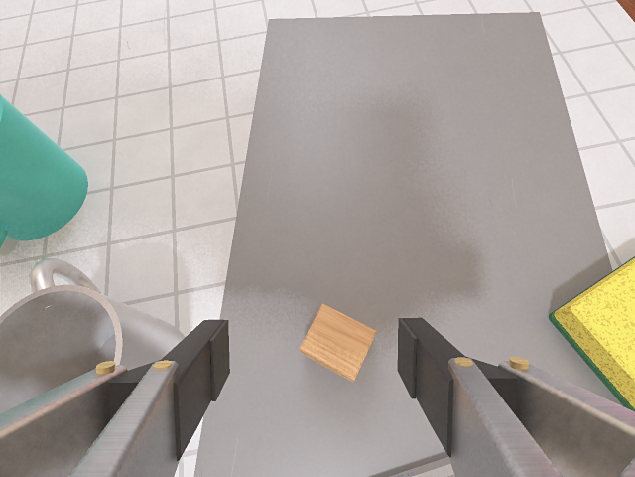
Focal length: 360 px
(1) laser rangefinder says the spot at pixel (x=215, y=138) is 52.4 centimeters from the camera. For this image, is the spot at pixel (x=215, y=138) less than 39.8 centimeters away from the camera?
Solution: no
